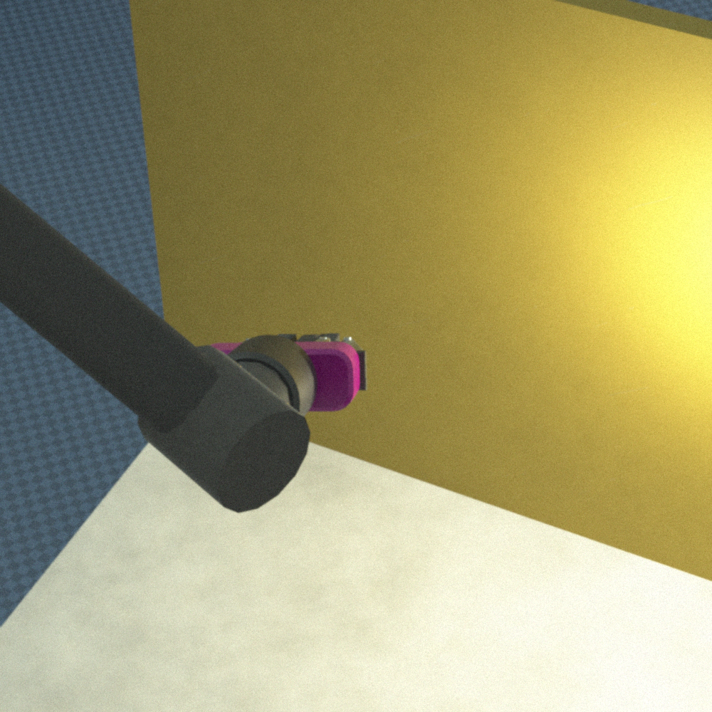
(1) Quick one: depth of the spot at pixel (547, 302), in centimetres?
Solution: 142.4cm from the camera.
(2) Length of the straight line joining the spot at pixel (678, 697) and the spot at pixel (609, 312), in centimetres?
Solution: ~29.7cm
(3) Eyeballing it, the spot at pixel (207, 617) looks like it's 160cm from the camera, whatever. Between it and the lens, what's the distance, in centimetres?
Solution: Its depth is about 151.4cm.
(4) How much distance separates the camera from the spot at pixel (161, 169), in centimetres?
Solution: That's 152.3cm.
